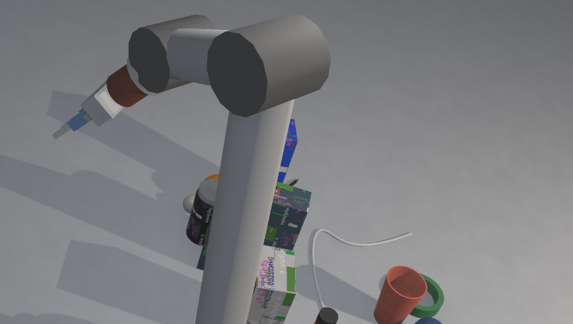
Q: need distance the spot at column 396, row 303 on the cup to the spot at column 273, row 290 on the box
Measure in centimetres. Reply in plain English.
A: Looks like 29 centimetres.
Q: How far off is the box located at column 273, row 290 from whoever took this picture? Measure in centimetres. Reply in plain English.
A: I'd say 123 centimetres.
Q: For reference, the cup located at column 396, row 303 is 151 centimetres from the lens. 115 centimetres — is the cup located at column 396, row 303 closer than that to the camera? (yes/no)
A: no
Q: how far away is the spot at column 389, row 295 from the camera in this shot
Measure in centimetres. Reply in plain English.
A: That's 151 centimetres.
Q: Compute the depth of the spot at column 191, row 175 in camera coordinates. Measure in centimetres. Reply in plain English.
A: Depth: 177 centimetres.
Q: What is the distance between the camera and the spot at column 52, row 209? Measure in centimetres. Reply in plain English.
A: That's 157 centimetres.
